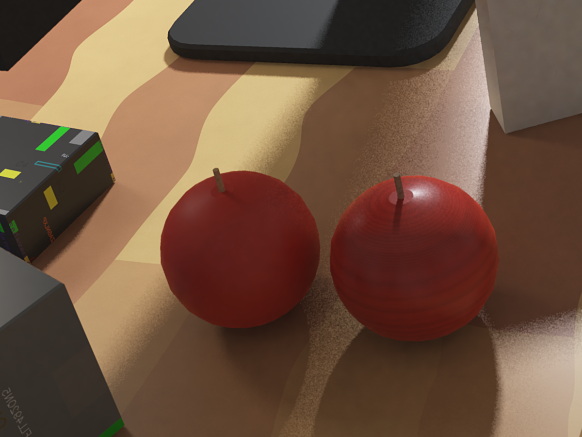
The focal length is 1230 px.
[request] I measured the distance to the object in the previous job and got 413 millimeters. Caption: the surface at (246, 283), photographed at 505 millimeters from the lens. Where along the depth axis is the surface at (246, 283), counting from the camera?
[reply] The camera is 505 millimeters from the surface at (246, 283).
